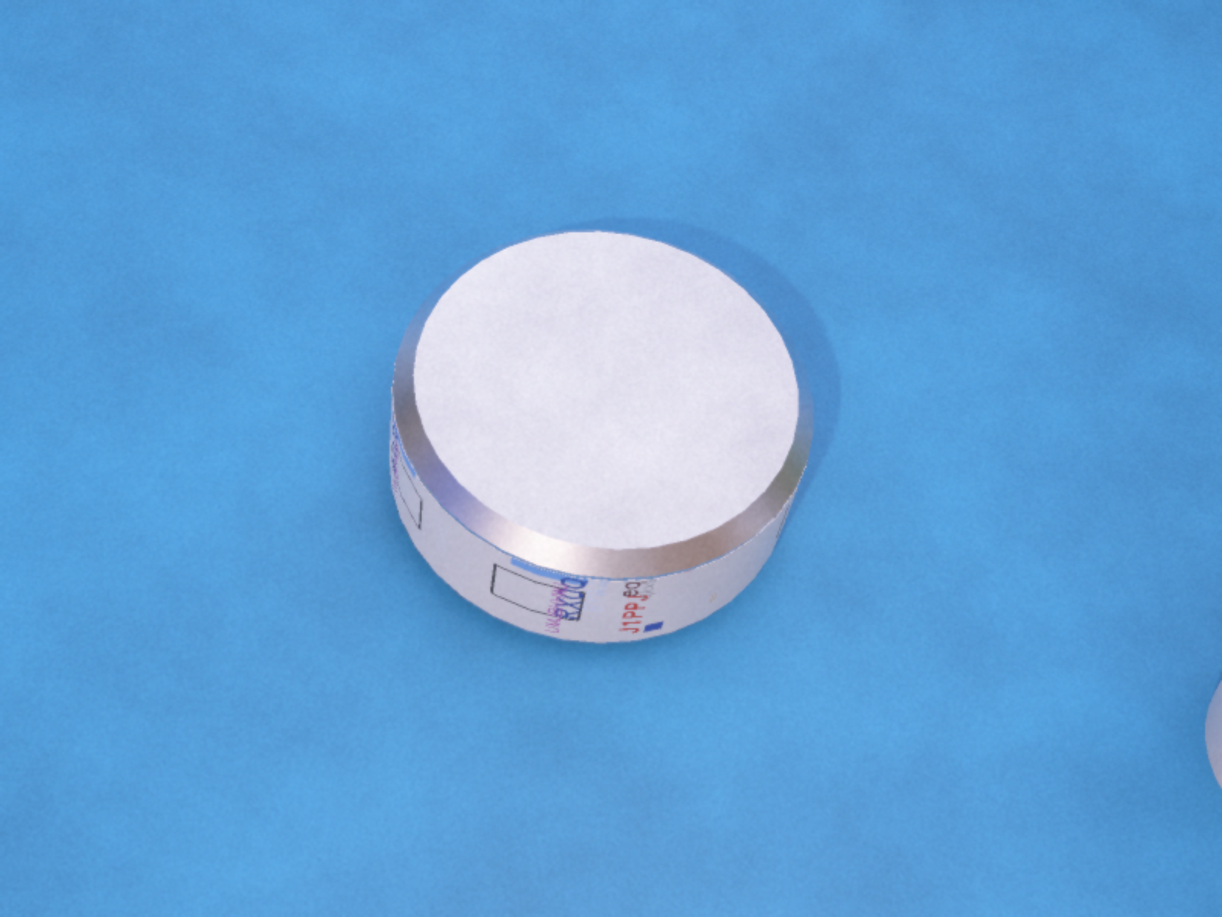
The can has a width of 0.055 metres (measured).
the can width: 0.055 metres
